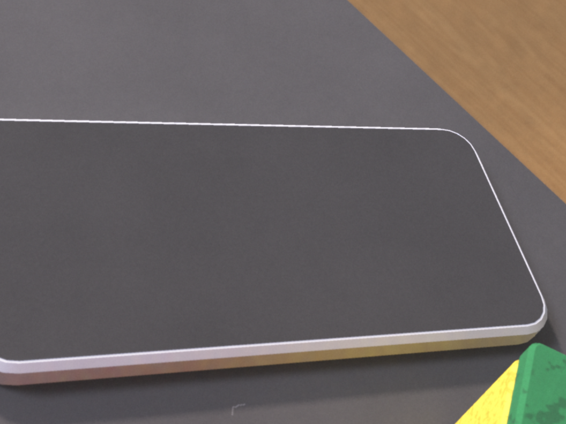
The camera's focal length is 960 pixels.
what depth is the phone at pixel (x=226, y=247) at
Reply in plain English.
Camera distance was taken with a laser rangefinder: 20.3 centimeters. The camera sees the phone at pixel (x=226, y=247) at a depth of 20.3 centimeters.
